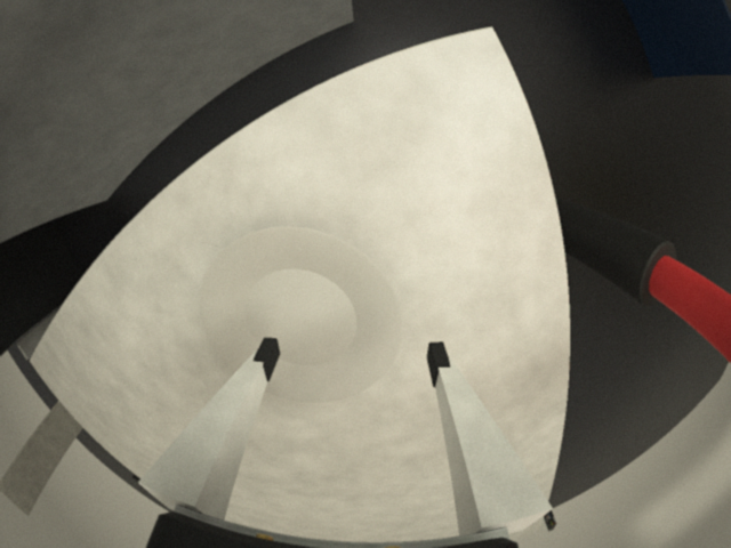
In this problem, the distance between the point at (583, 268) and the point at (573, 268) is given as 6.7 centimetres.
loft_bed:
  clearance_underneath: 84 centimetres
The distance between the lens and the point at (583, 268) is 111.7 centimetres.
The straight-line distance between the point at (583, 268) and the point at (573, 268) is 6.7 centimetres.
